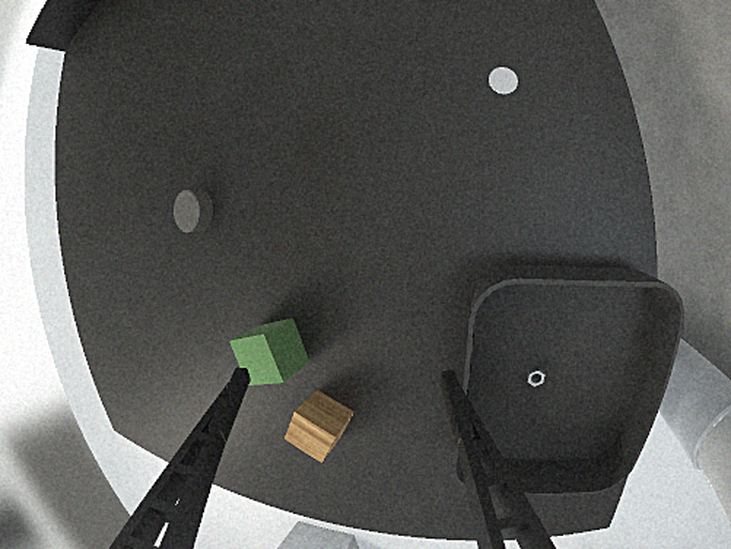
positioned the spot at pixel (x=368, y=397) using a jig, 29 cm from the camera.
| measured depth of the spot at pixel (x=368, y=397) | 29 cm |
